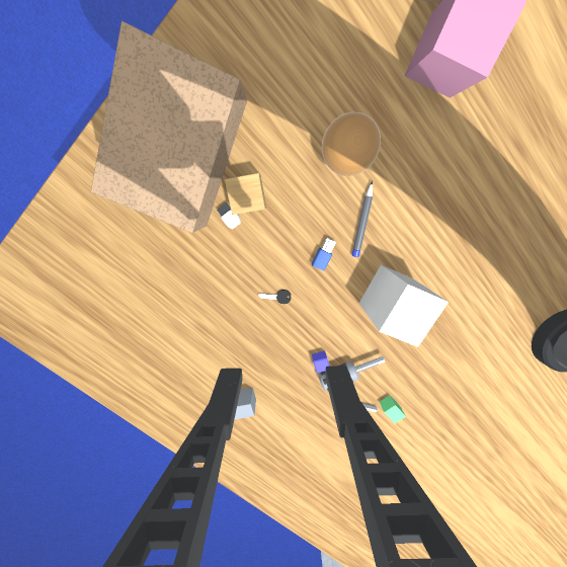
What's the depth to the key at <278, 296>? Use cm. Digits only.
34.7

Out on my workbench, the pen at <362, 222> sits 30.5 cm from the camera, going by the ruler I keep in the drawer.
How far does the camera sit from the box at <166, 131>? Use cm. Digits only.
23

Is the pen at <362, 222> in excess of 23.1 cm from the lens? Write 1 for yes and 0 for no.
1

